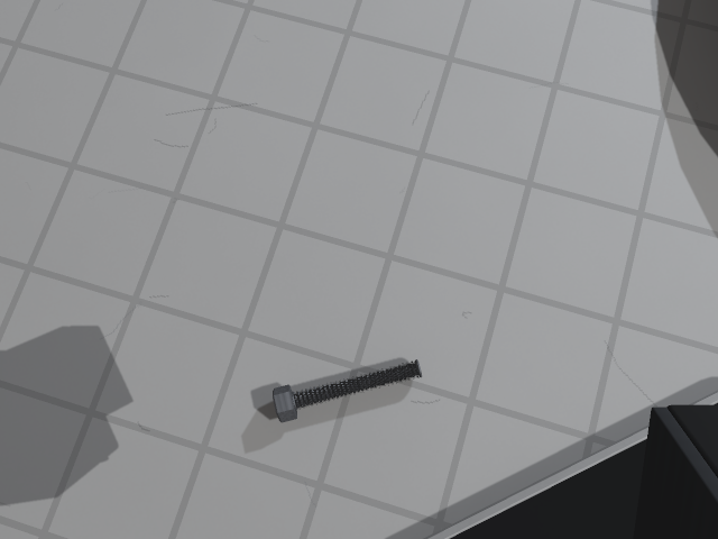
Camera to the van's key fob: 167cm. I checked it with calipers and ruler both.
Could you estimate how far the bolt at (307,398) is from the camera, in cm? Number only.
18.9
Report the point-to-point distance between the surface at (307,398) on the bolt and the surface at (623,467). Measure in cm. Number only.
7.9
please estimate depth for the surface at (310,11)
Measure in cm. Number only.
22.4
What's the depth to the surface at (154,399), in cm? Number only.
19.6
